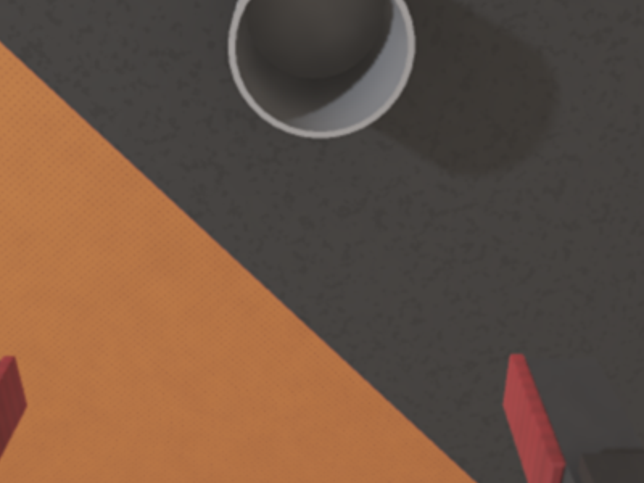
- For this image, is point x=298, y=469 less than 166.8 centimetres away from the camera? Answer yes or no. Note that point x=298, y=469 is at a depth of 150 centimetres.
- Yes.
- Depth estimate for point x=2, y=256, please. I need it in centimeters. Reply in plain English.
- Depth: 122.9 centimetres.
